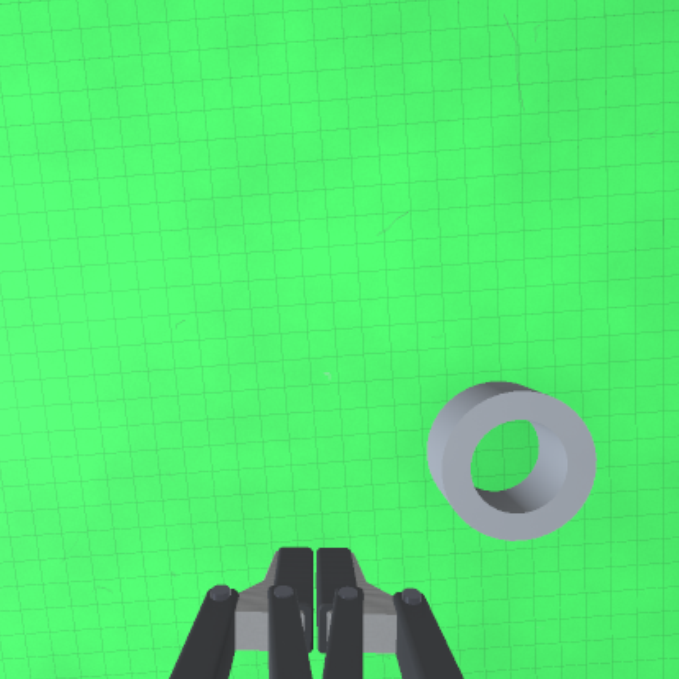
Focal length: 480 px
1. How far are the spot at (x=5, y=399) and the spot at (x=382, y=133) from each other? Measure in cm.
About 16.5 cm apart.
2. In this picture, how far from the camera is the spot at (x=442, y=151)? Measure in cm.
Estimated at 17.1 cm.
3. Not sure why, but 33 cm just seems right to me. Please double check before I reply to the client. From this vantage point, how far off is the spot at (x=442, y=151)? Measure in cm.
17.1 cm from the camera.
